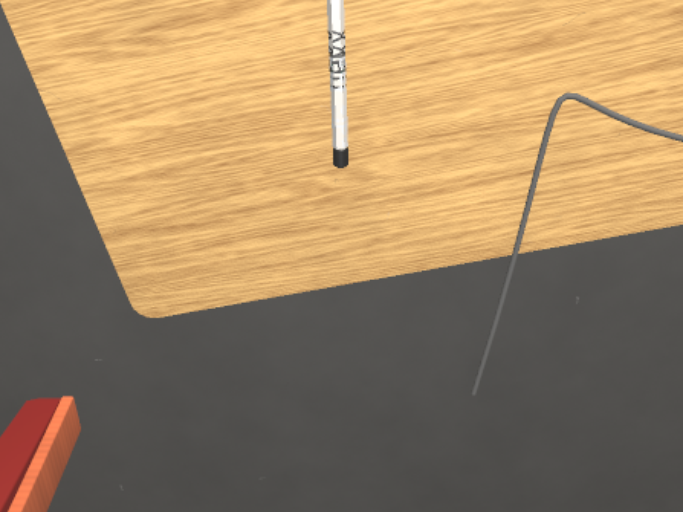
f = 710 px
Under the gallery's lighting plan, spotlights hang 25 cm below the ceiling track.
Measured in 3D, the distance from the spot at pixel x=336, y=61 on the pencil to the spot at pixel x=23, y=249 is 23.2 cm.
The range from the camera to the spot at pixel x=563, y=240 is 45.2 cm.
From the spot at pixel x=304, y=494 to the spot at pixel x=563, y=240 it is 28.7 cm.
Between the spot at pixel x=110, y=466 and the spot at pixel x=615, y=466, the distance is 39.3 cm.
